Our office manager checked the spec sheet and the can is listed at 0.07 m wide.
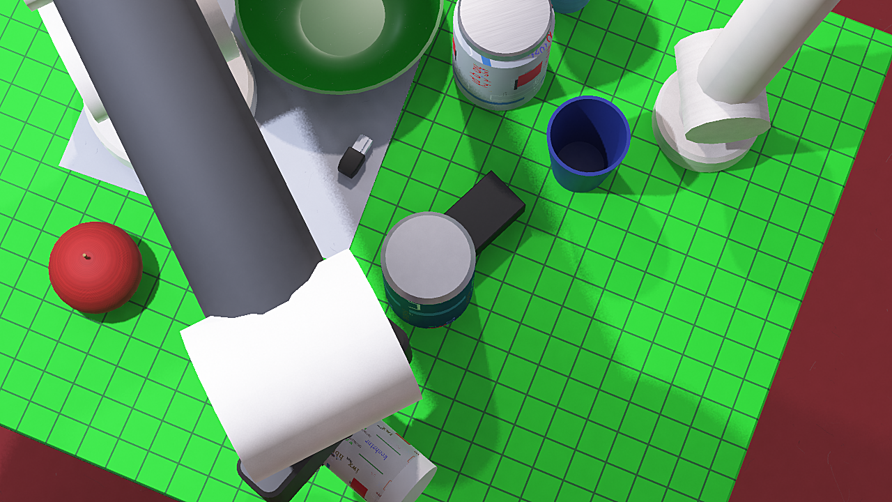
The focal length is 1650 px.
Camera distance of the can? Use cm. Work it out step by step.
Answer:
Physical size ≈ 7.0 cm (from the question)
Opposite edges: (382, 270), (474, 270)
Apparent size = 474 − 382 = 92 px
Distance = focal length × physical size / apparent size = 1650 × 7.0 / 92 = 125.5 cm
